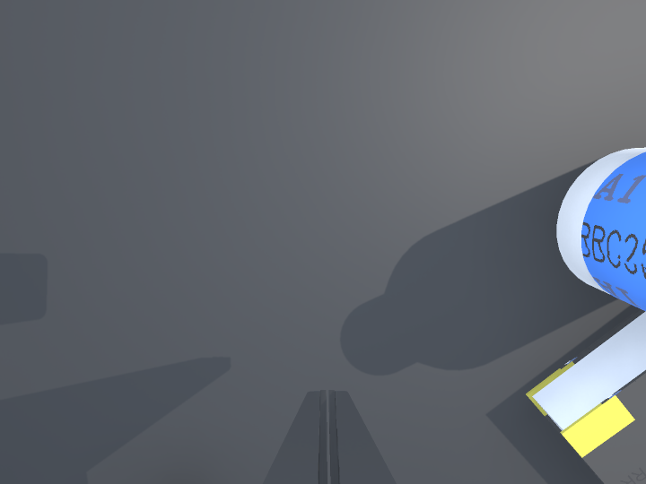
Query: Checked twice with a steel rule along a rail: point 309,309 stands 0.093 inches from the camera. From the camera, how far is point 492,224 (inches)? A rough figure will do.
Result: 6 inches
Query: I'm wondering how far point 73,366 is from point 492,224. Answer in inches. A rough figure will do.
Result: 7 inches
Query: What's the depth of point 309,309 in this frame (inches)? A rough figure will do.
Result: That 0.093 inches doesn't fit this picture. I'd estimate 6 inches.
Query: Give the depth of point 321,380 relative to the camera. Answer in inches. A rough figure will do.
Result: 7 inches
